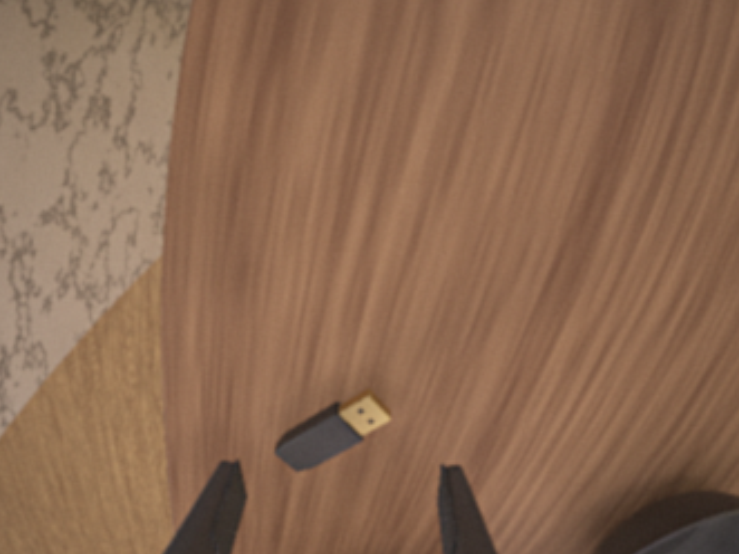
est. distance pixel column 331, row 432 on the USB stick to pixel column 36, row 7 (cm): 48
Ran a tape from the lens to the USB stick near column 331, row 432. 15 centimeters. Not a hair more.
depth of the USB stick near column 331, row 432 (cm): 15
